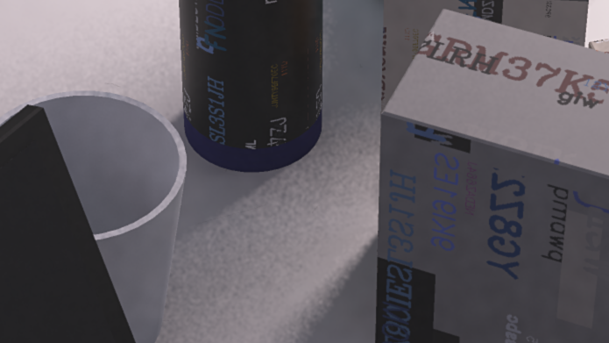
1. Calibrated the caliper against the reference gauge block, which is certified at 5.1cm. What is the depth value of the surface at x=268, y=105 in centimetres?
123.8
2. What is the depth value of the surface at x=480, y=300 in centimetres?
90.8
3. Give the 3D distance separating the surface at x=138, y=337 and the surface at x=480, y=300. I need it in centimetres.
29.4
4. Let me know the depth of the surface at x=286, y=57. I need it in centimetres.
122.3
